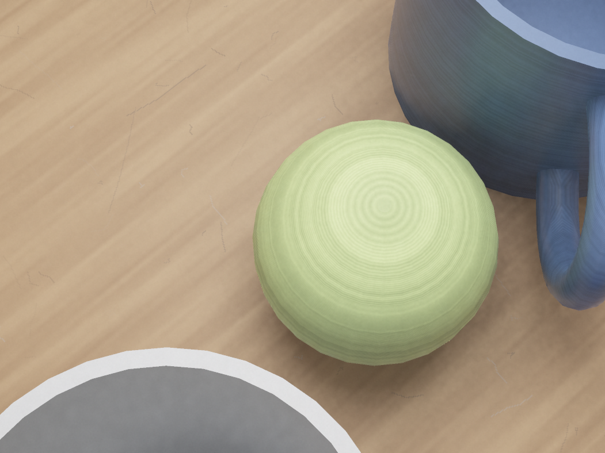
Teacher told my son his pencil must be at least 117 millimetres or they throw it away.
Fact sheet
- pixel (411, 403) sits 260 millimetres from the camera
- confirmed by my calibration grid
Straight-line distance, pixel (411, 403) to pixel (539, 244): 55 millimetres.
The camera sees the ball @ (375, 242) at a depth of 210 millimetres.
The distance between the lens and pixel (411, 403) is 260 millimetres.
